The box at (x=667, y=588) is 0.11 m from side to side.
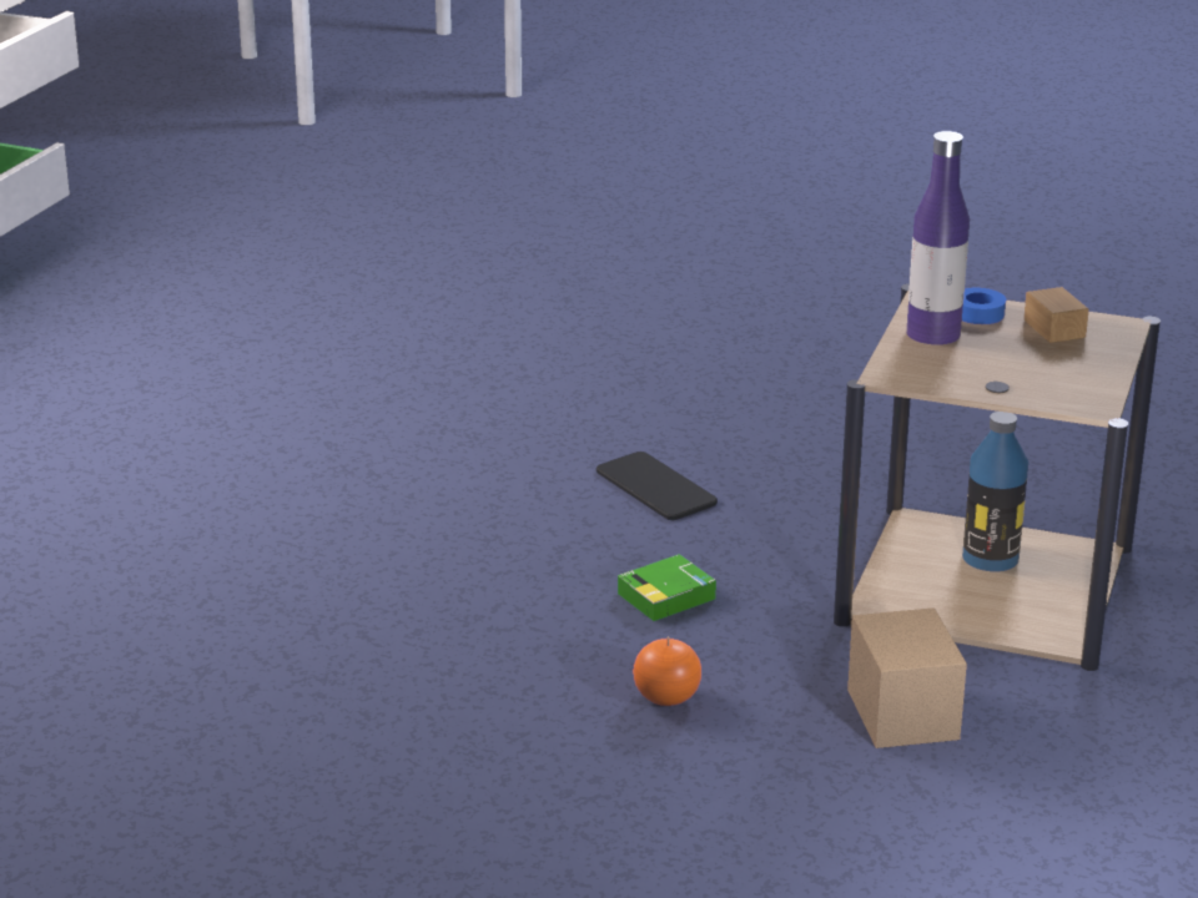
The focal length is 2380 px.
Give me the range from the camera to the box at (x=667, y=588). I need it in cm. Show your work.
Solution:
Actual size = 11.0 cm (as stated)
Edges: (628, 600), (706, 573)
Size in the image = √((706 - 628)² + (600 - 573)²) = 83 px
Distance = focal length · actual size / size in the image = 2380 · 11.0 / 83 = 315.4 cm
